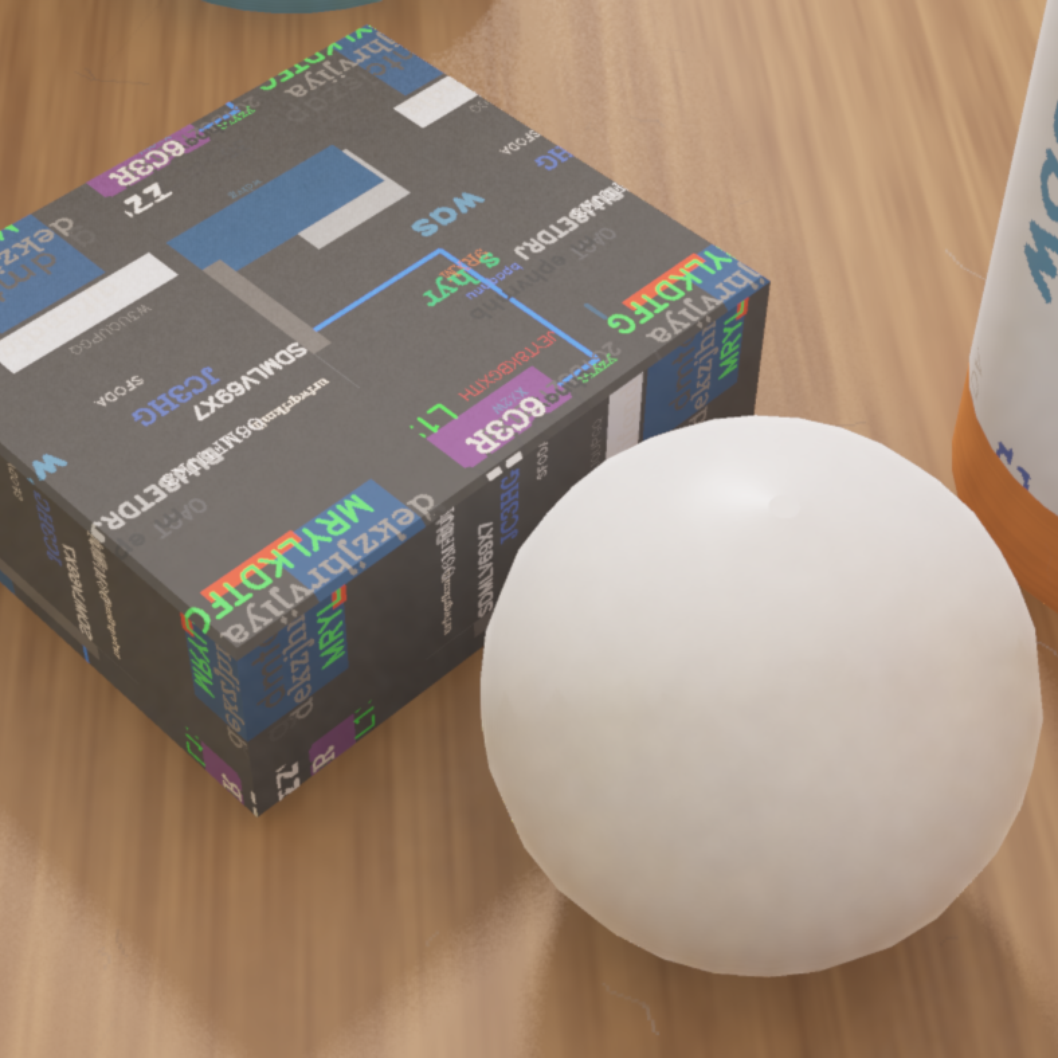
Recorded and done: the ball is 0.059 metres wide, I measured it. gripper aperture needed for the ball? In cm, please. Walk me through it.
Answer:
Real size = 5.9 cm (your figure)
No estimate is needed, so the answer is 5.9 cm.
